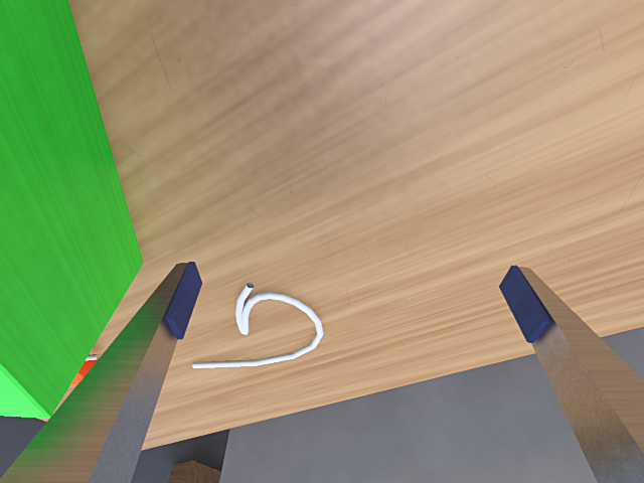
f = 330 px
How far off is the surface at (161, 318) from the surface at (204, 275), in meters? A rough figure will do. Straight-line distance, the surface at (204, 275) to the surface at (161, 318): 0.14 m.
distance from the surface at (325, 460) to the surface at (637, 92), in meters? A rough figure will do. Straight-line distance, the surface at (325, 460) to the surface at (637, 92): 0.53 m.
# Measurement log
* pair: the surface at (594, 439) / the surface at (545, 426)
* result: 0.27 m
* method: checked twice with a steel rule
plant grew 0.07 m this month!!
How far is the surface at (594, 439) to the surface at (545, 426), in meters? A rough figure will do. The surface at (594, 439) and the surface at (545, 426) are 0.27 m apart.
